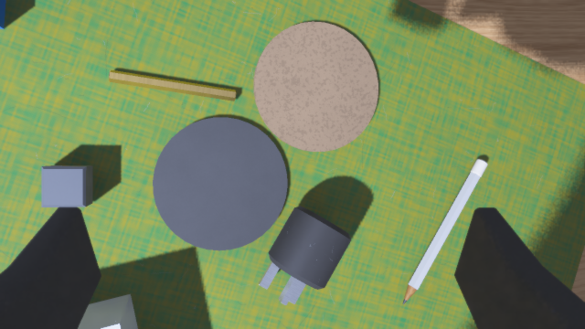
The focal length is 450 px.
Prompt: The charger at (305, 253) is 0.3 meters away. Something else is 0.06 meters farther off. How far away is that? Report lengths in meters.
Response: 0.36 meters.

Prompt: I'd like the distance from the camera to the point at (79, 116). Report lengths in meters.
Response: 0.309 meters.

